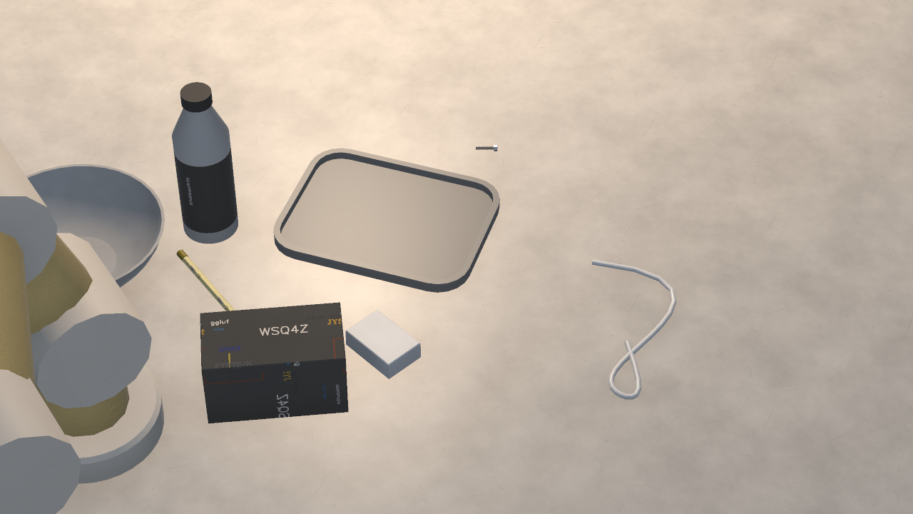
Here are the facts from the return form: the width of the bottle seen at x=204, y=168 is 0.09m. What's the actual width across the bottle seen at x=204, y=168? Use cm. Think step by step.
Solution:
True size = 9.0 cm (as stated)
So the width is 9.0 cm.
